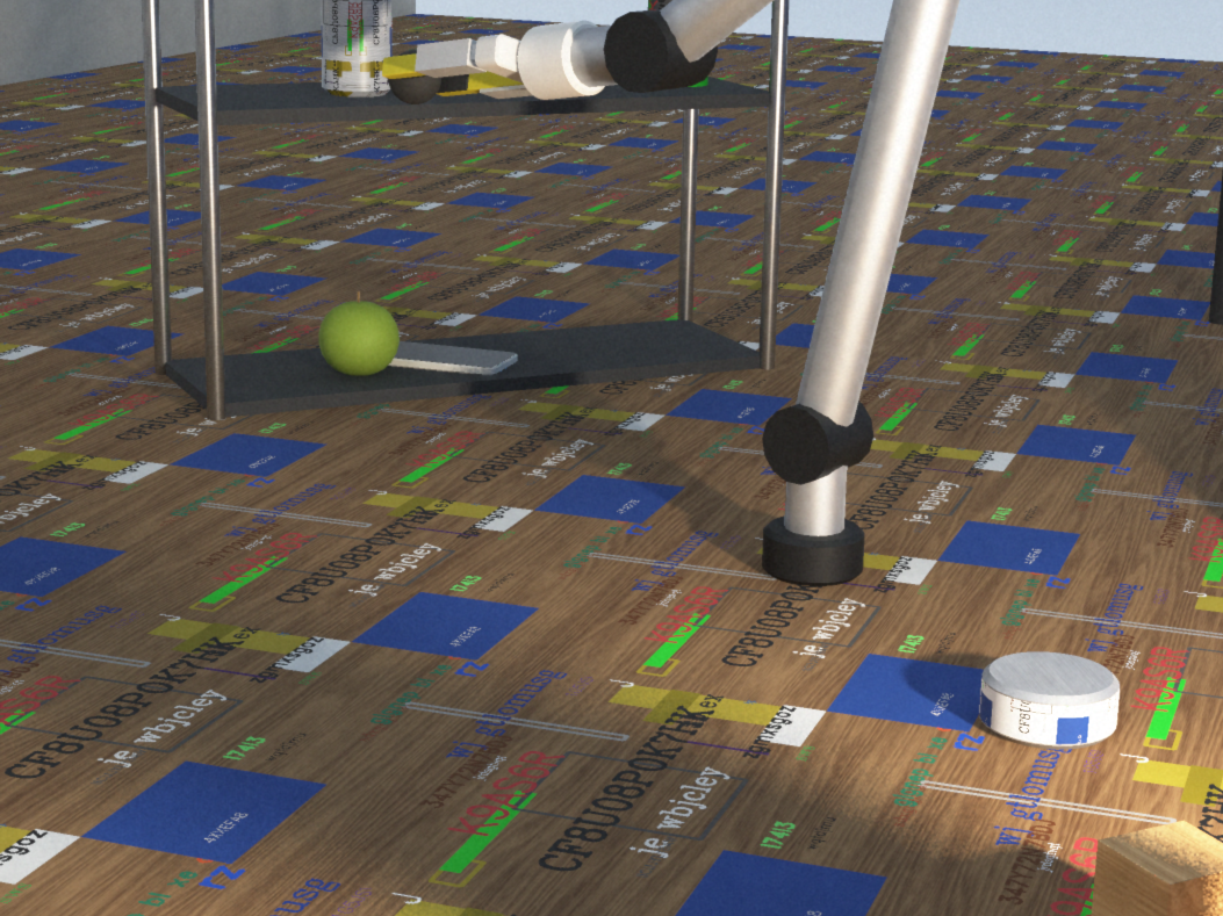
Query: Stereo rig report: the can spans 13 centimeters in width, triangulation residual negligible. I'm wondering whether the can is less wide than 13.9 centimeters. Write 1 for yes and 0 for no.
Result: 1
